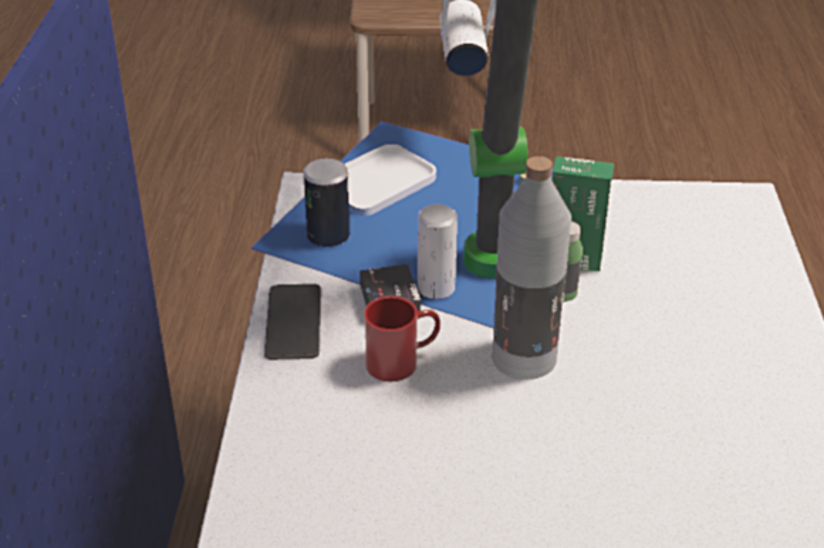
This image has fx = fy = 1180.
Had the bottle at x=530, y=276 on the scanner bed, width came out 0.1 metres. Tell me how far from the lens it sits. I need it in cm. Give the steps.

Physical span ≈ 10.0 cm (from the question)
Endpoints: (498, 266), (566, 270)
Span in the image = sqrt((566 - 498)^2 + (270 - 266)^2) = 68 px
Depth = focal length * physical span / span in the image = 1180 * 10.0 / 68 = 173.5 cm
